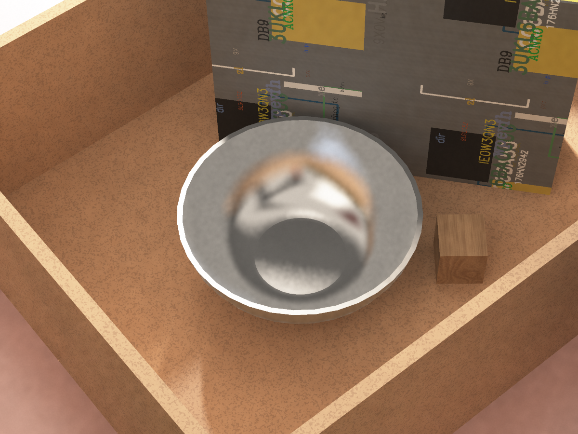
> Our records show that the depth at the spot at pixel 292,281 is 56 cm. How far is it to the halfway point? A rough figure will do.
28 cm.
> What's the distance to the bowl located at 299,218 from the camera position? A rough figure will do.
58 cm.
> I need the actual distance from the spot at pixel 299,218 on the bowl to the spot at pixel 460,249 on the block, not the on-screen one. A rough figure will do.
7 cm.
